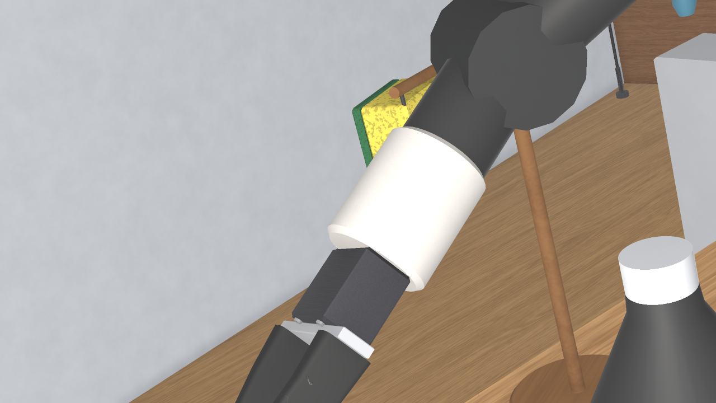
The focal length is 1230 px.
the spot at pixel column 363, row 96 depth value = 371.1cm
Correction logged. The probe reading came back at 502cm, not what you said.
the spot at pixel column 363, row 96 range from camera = 502cm
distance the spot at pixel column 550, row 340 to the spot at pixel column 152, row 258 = 142.8cm
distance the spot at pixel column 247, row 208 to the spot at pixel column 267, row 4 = 77.1cm
